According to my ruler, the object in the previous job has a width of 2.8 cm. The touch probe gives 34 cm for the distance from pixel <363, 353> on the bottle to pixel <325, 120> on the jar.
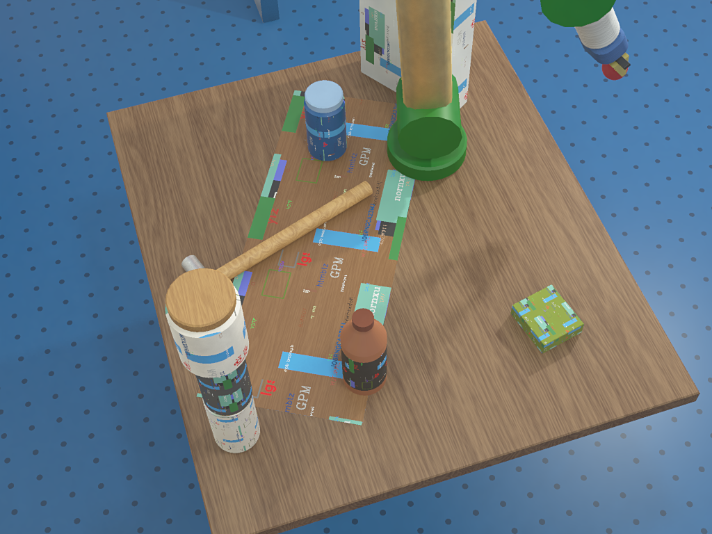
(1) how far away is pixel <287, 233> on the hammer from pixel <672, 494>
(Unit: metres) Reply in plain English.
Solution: 0.77m
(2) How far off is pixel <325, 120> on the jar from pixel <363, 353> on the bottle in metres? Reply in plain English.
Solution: I get 0.34m.
